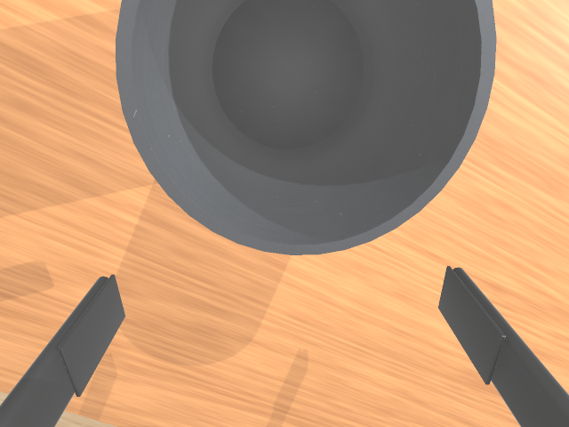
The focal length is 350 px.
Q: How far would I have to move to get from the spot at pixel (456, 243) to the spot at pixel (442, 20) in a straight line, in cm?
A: 16.1
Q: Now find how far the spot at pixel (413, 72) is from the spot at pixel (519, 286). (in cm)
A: 18.8
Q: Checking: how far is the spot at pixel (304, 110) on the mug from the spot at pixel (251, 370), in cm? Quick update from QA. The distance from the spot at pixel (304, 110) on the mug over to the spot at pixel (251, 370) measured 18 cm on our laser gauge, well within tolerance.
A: 18
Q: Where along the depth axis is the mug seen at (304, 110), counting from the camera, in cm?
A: 17.6
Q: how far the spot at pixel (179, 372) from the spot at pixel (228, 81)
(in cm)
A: 19.6
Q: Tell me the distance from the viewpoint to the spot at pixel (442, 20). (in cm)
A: 8.3
